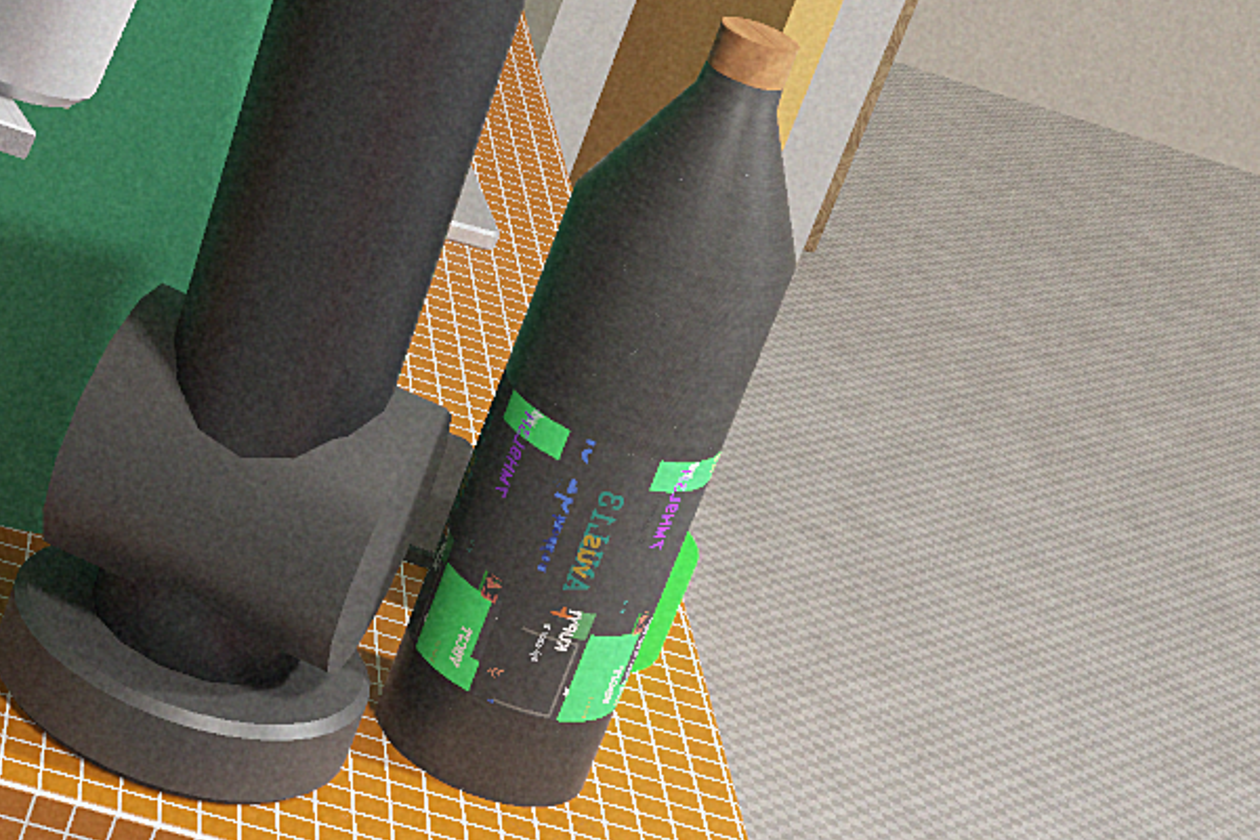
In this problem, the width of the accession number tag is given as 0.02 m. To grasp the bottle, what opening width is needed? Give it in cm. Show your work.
Distance from the camera ≈ 124.5 cm
Edges: (506, 365), (721, 451)
Apparent size = √((721 - 506)² + (451 - 365)²) = 232 px
Focal length ≈ 3310 px
Real size = distance from the camera × apparent size / focal length = 124.5 × 232 / 3310 = 8.7 cm
